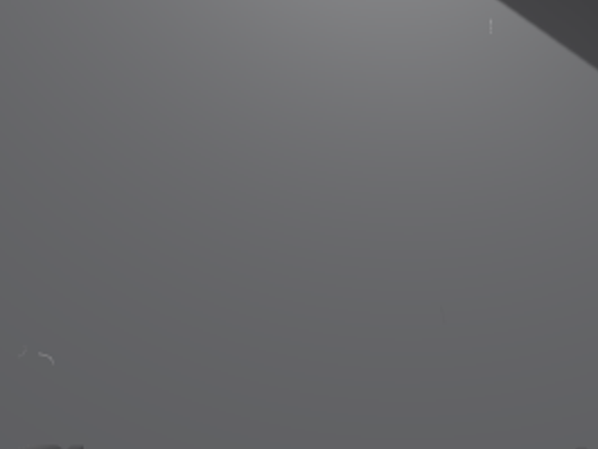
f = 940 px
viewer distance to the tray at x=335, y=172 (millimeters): 182
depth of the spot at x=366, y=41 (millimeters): 180
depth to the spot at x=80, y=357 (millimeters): 189
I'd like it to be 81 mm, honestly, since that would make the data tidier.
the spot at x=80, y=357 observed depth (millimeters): 189
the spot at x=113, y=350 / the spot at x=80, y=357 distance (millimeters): 7
